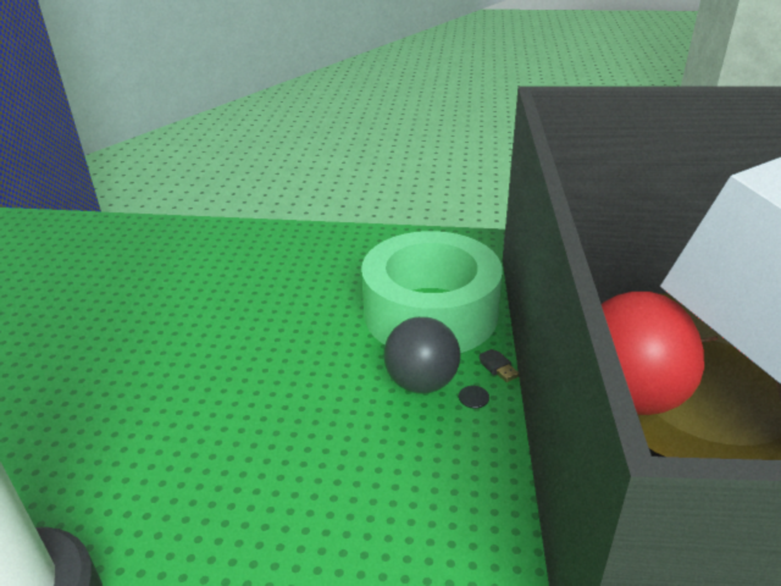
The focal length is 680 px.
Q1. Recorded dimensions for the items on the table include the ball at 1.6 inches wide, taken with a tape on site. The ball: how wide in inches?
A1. 1.6 inches

